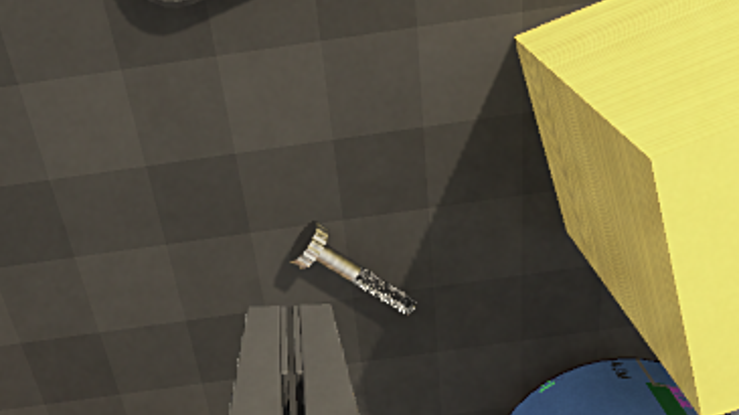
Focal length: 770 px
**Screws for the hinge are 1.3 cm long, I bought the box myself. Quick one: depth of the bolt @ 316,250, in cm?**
about 18.7 centimeters

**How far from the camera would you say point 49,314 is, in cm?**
about 19.9 centimeters

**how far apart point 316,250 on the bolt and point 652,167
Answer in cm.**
about 9 centimeters

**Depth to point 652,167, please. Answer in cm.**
about 11.7 centimeters

